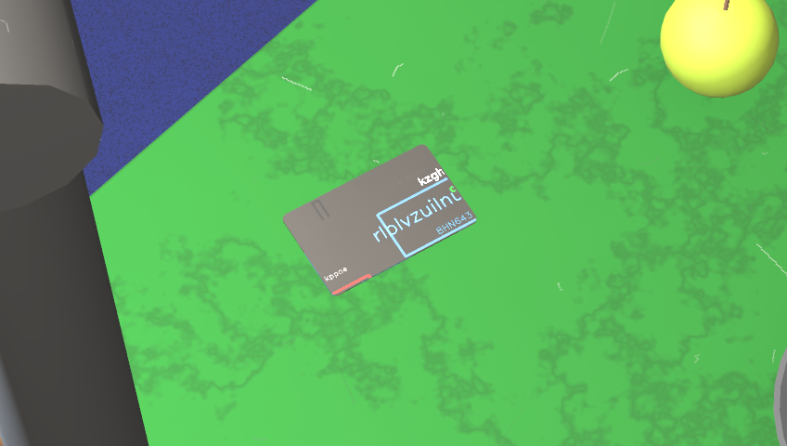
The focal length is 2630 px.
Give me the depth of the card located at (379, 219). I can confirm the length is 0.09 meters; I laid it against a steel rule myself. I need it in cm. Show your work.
True span: about 9.0 cm (from the question)
Edges: (307, 257), (451, 181)
Span in pixels = sqrt((451 - 307)^2 + (257 - 181)^2) = 163 px
Depth = focal length * true span / span in pixels = 2630 * 9.0 / 163 = 145.2 cm
